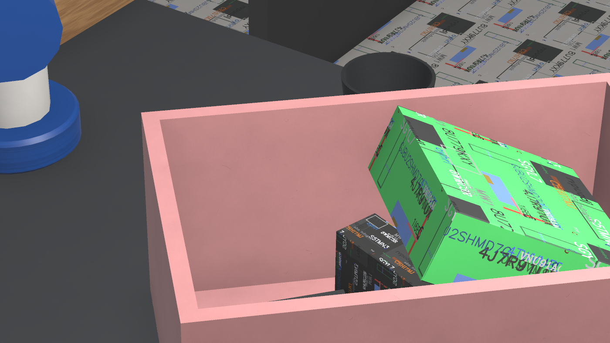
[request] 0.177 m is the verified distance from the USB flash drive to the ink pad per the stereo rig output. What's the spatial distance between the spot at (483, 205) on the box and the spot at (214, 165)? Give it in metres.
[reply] ~0.24 m
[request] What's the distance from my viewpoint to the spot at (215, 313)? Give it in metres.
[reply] About 1.07 m.
